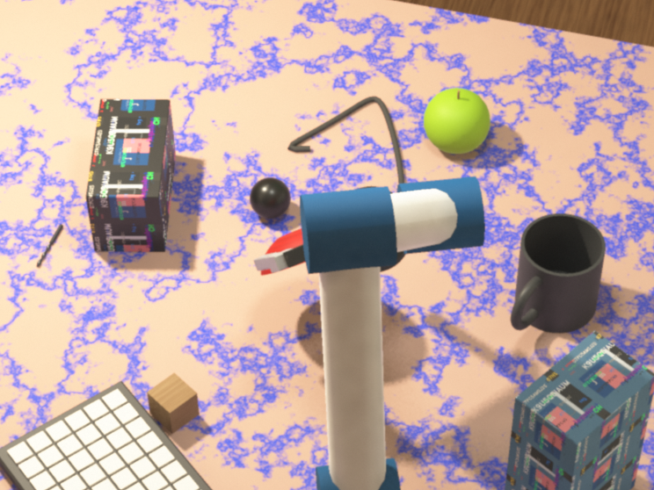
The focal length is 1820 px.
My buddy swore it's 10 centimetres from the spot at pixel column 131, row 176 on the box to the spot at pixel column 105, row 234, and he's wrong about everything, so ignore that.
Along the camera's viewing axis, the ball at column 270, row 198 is 173 centimetres out.
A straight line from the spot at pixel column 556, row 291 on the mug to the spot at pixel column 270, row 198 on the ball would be 29 centimetres long.
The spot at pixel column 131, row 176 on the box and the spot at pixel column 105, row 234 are 6 centimetres apart.
